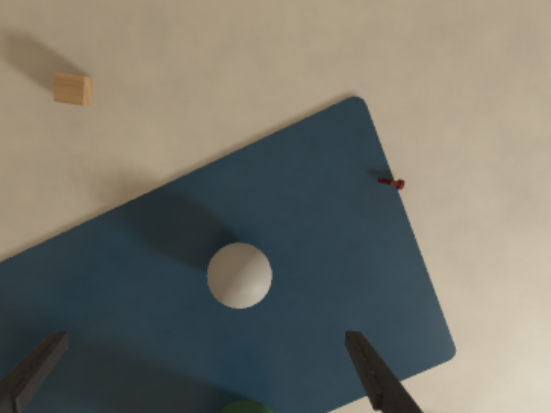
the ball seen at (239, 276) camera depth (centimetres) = 32
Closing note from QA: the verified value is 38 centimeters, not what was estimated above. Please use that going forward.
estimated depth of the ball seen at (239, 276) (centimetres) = 38
